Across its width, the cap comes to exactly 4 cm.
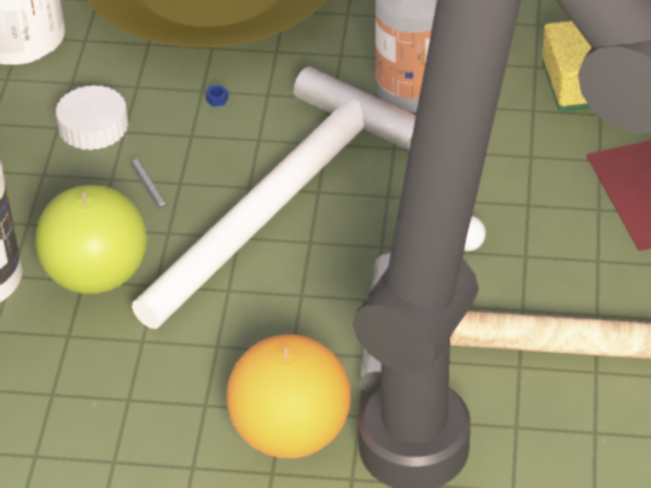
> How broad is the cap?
4 cm.
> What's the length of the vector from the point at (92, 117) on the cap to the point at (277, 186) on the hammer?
Roughly 13 cm.
